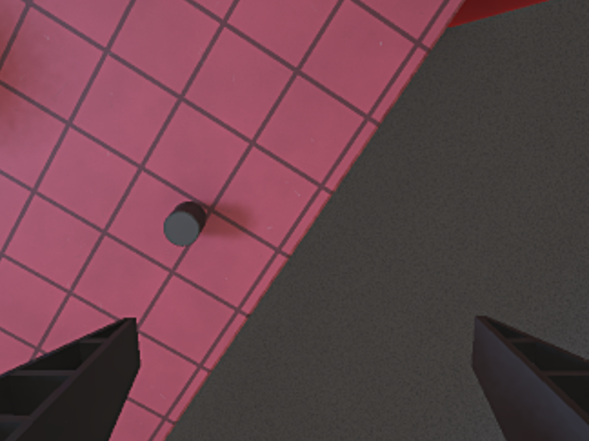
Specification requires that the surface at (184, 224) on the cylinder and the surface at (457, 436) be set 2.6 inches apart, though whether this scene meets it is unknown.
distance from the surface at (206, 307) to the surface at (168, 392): 2.6 inches.
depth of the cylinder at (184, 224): 10.9 inches.
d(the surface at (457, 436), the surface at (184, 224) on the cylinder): 40.1 inches.
